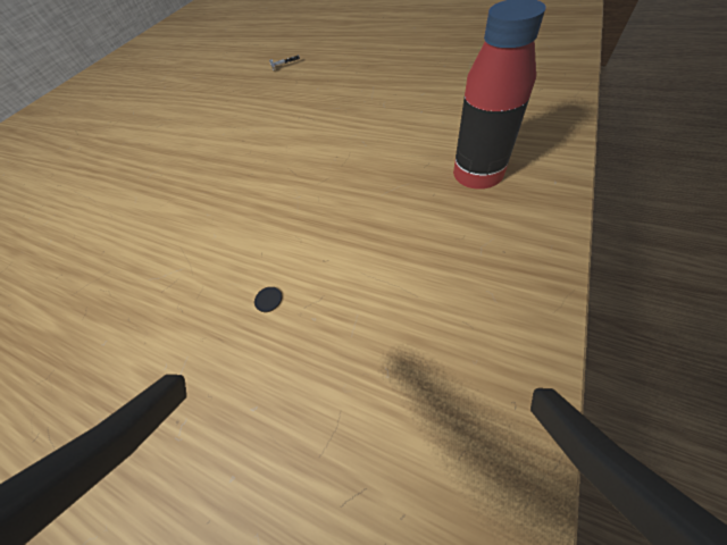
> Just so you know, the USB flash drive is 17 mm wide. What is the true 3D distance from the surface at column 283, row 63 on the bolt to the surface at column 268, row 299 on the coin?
Straight line: 381 mm.
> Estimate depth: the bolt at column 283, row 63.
423 mm or so.
